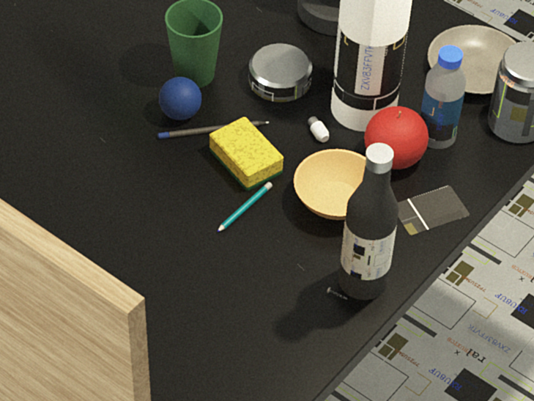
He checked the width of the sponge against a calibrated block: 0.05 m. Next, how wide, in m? 0.05 m
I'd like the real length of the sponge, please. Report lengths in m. 0.07 m
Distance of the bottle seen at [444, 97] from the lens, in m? 1.47 m
